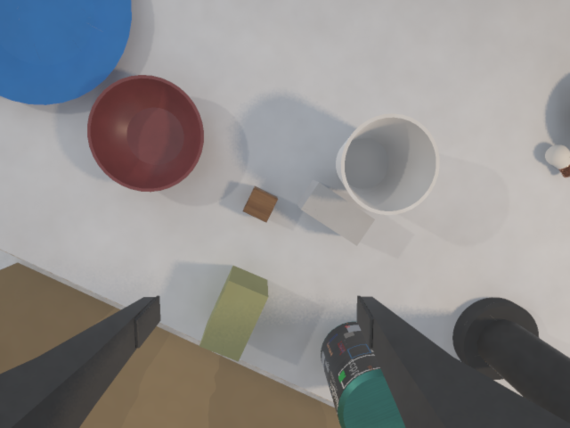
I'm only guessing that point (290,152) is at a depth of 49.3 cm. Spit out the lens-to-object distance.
41.7 cm

